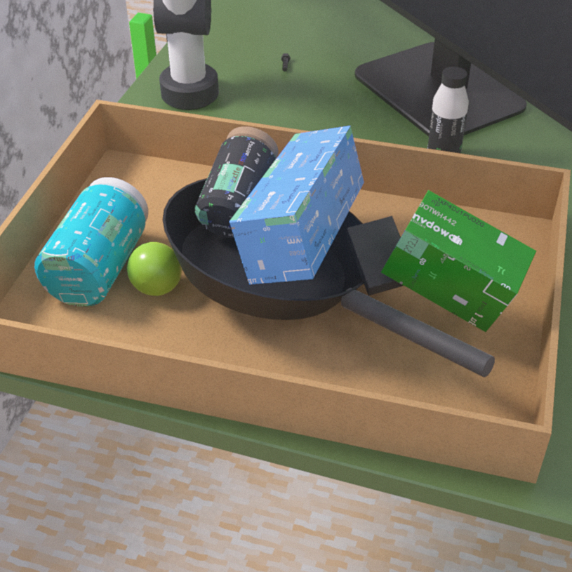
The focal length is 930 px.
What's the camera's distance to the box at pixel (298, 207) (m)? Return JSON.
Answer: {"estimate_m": 0.891}
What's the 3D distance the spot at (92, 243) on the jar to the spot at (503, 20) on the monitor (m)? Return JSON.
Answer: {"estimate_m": 0.591}
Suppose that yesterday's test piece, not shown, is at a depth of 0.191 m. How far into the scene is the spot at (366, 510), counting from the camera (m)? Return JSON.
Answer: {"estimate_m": 1.83}
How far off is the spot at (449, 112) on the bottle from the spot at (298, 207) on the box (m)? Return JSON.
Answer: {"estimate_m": 0.364}
